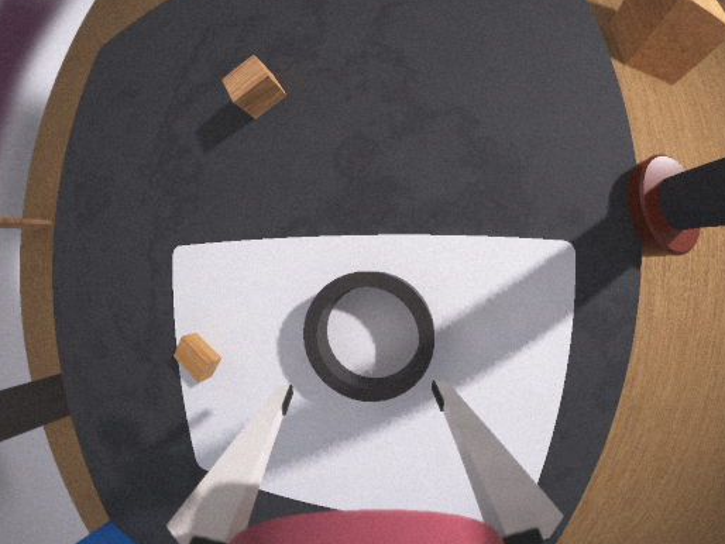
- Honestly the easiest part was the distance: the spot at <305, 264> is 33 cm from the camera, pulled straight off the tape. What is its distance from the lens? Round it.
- 33 cm
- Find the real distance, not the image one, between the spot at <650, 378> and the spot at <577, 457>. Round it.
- 157 cm
